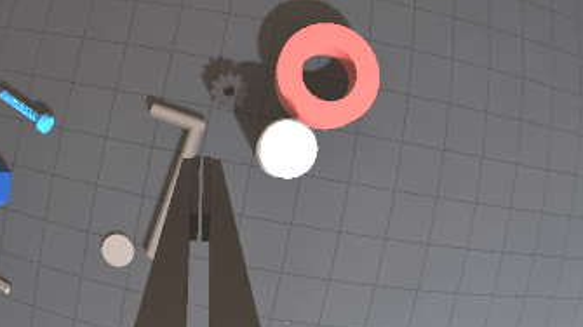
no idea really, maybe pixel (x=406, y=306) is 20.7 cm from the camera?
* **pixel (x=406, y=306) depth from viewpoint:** 26.6 cm.
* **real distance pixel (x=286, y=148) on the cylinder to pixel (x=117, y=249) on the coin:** 11.8 cm.
